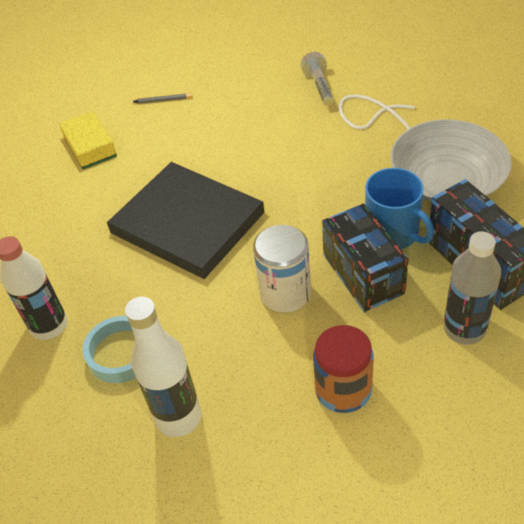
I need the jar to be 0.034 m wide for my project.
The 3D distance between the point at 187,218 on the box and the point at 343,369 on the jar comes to 0.401 m.
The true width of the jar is 0.071 m.
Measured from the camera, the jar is 0.892 m away.
